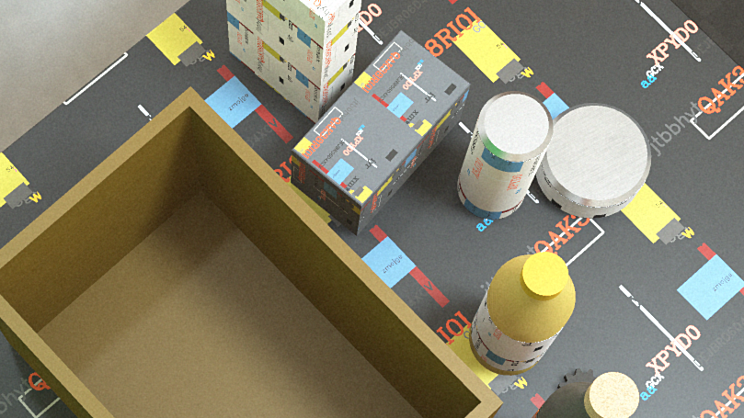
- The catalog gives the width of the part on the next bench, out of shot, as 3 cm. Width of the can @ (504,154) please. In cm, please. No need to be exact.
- 5 cm.
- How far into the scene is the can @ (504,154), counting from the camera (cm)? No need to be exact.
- 108 cm.
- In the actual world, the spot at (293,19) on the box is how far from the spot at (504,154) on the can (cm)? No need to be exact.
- 17 cm.
